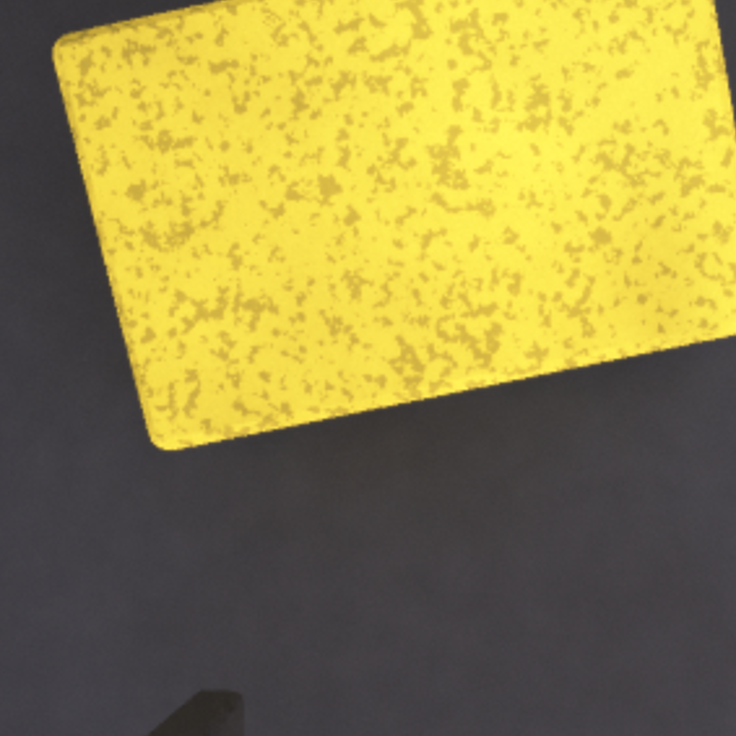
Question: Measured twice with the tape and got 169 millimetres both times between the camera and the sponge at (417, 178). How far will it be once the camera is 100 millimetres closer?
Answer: 69 millimetres

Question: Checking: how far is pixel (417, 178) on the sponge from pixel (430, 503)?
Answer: 87 millimetres

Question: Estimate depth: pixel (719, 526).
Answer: 209 millimetres

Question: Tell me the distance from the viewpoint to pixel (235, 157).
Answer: 174 millimetres

